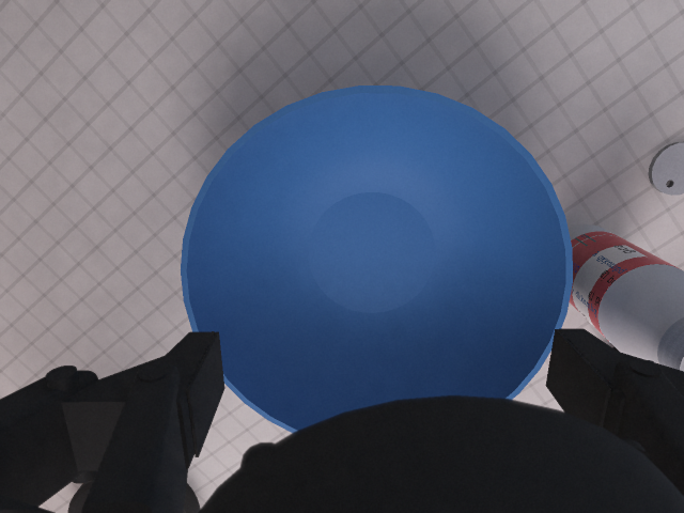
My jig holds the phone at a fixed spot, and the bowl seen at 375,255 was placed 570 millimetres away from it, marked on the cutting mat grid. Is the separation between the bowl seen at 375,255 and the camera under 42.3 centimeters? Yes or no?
No
